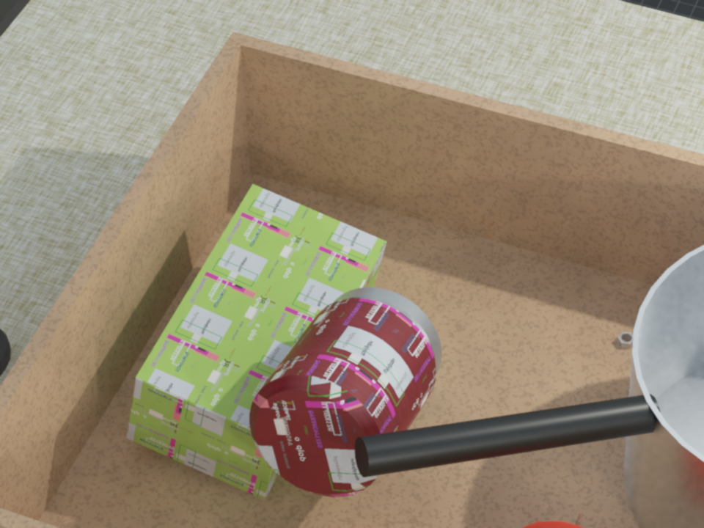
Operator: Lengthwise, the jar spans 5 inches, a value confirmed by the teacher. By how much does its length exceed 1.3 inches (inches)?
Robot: 3.7
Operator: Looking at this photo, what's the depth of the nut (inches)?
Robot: 54.6
